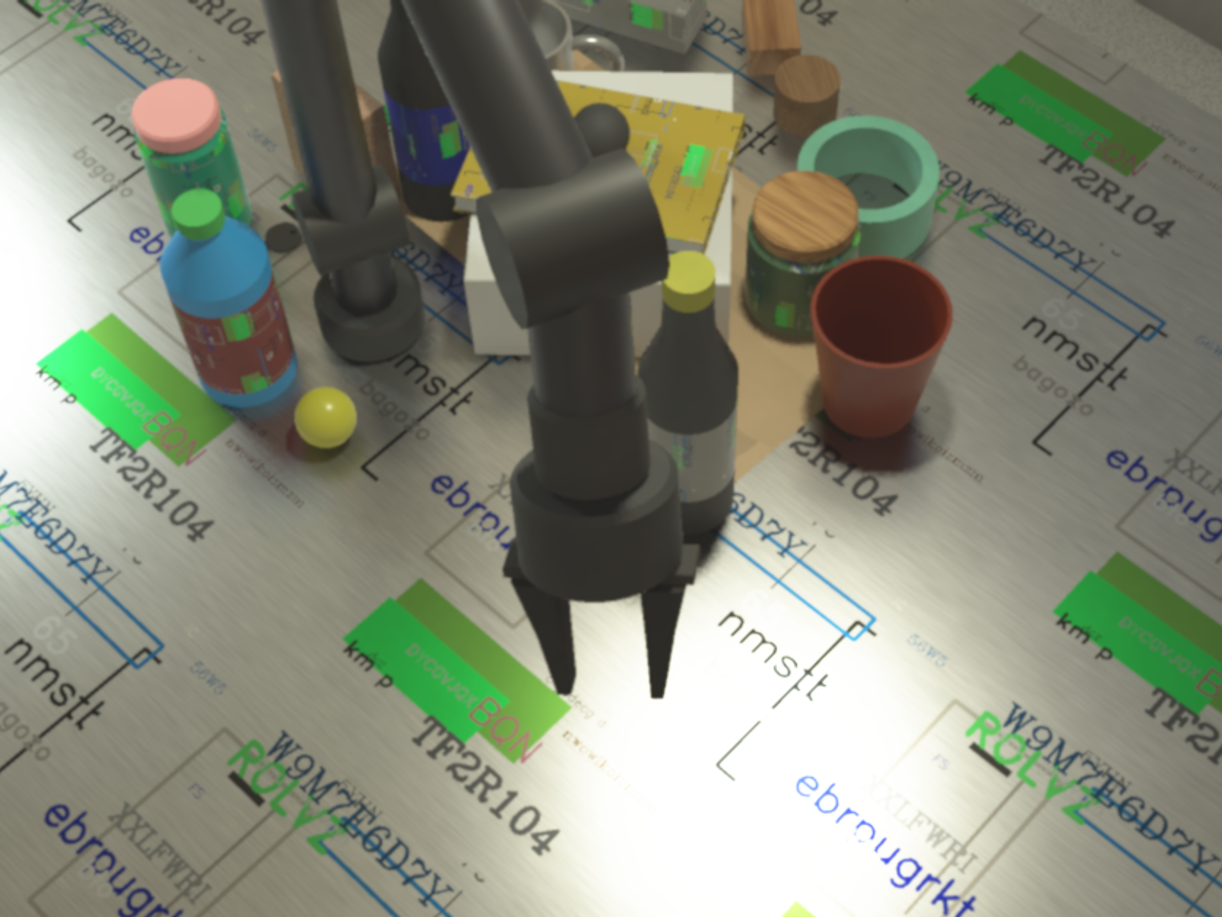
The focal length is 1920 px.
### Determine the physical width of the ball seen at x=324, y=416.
0.04 meters.

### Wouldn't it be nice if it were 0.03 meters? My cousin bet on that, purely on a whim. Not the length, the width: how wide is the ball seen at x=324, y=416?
0.04 meters.

